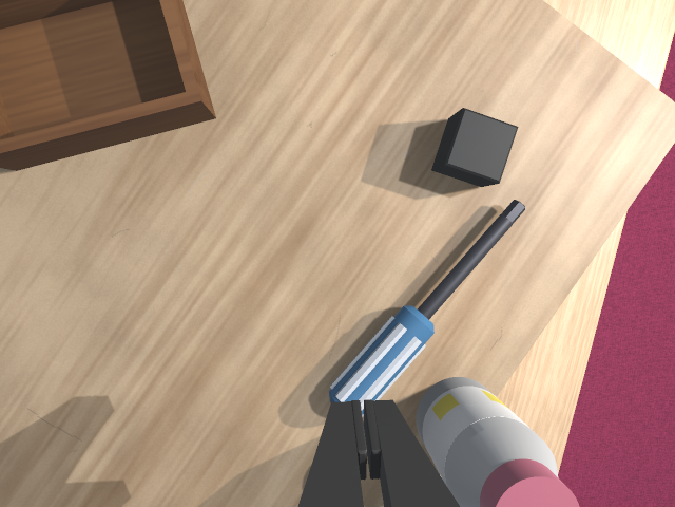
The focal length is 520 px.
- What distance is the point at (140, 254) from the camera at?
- 25 cm
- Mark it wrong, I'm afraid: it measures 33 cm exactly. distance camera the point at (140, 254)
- 33 cm
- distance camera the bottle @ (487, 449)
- 25.4 cm
